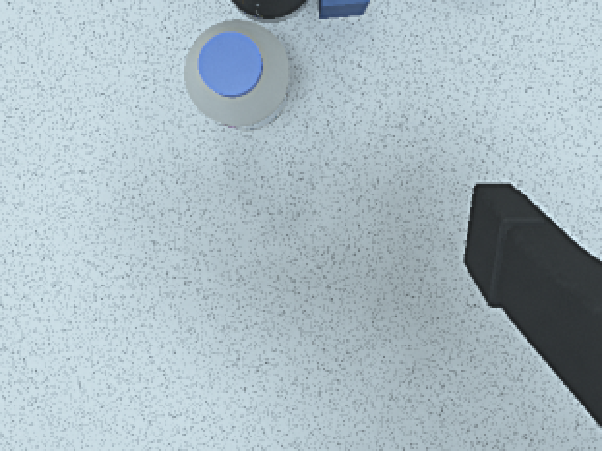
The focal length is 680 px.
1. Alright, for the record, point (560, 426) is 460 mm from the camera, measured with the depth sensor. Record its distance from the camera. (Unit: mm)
460
